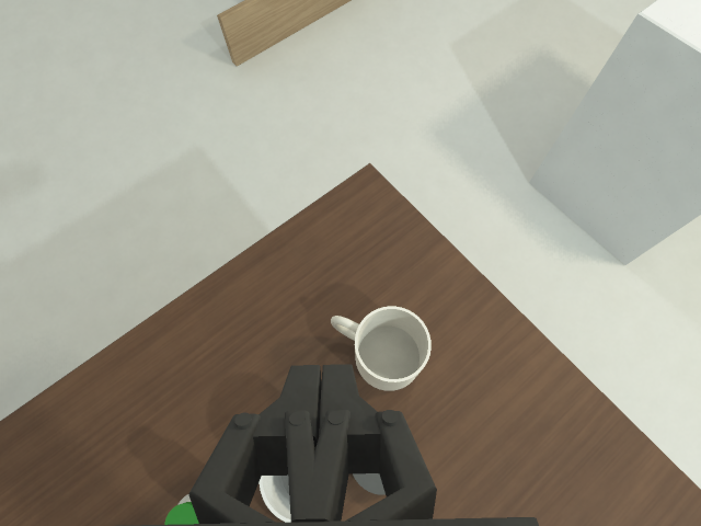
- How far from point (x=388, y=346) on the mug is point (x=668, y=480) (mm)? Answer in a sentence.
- My estimate is 338 millimeters.
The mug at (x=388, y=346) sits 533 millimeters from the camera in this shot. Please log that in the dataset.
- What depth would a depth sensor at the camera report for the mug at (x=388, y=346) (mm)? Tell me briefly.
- Using the given value, 533 millimeters.
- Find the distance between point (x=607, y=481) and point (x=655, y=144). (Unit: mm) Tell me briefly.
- Straight line: 1048 millimeters.
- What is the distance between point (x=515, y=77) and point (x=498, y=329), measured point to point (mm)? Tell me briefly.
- Straight line: 1698 millimeters.
